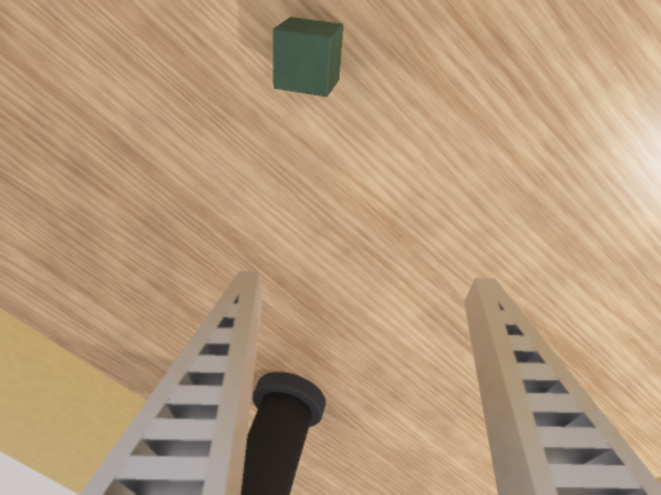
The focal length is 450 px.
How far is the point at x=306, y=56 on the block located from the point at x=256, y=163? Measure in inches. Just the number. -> 4.7
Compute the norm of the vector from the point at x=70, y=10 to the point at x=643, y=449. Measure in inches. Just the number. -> 26
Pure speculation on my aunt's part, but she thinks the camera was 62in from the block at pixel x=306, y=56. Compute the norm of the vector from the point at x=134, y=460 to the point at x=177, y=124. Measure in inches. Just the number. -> 13.5
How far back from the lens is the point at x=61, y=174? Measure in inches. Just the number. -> 17.1
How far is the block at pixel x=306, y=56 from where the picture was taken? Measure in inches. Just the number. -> 10.9
